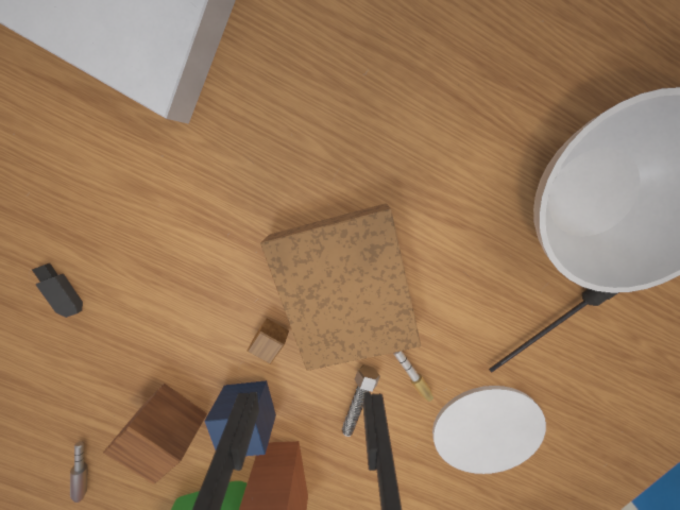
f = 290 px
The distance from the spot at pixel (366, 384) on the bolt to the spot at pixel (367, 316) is 2.4 inches.
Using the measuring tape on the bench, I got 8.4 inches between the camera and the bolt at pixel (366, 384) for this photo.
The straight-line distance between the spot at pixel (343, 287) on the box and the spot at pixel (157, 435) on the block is 6.7 inches.
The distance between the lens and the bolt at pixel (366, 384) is 8.4 inches.
